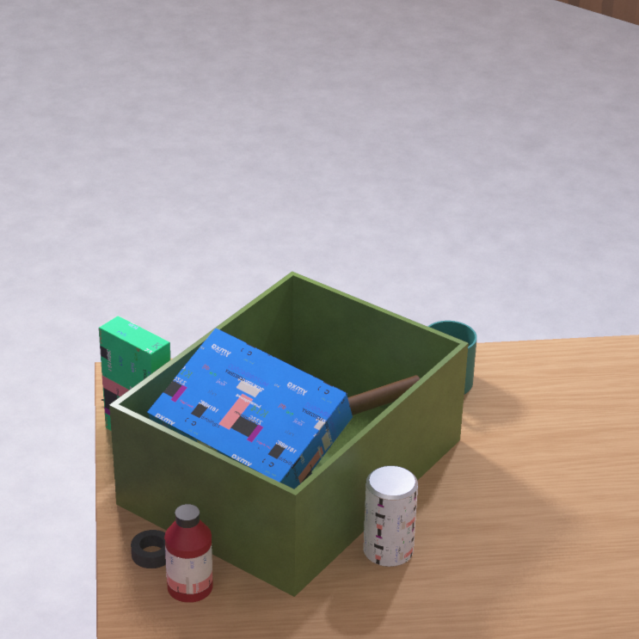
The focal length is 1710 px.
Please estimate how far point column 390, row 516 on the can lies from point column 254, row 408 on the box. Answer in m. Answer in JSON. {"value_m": 0.22}
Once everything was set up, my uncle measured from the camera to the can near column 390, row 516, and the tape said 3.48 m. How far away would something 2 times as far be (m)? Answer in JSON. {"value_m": 6.96}
